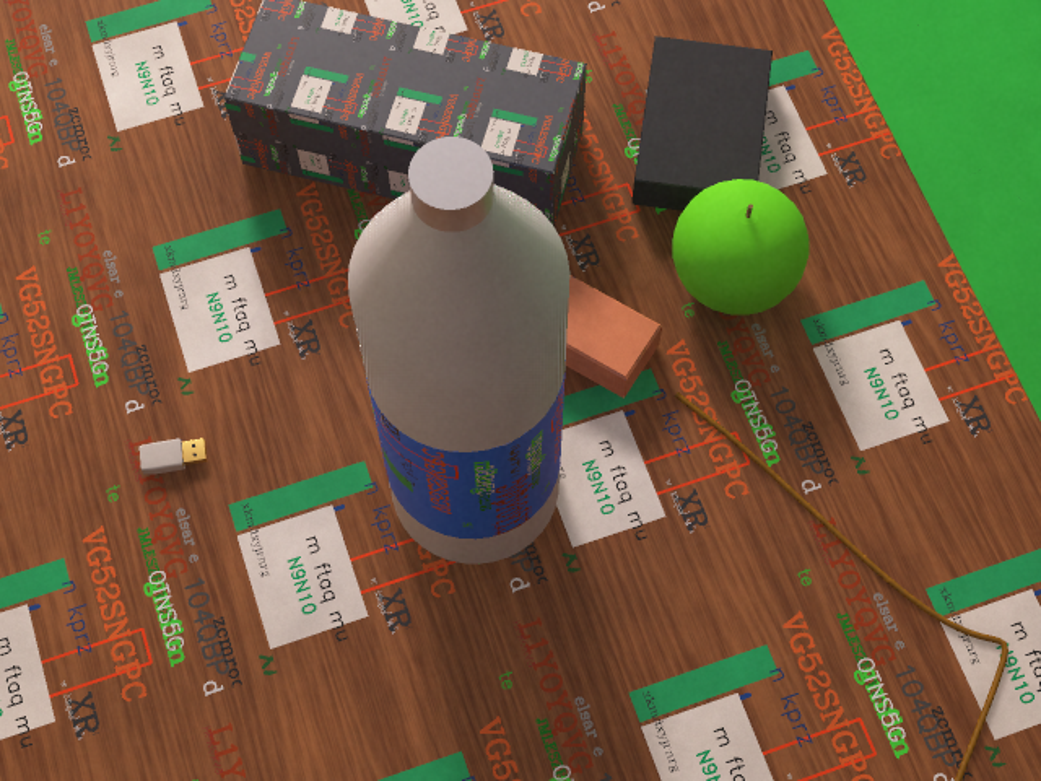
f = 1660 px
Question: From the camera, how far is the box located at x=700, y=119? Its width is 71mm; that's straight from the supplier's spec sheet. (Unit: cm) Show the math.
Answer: Physical span ≈ 7.1 cm (as stated)
Opposite edges: (643, 120), (761, 134)
Span in pixels = √((761 - 643)² + (134 - 120)²) = 119 px
Distance = focal length × physical span / span in pixels = 1660 × 7.1 / 119 = 99.0 cm
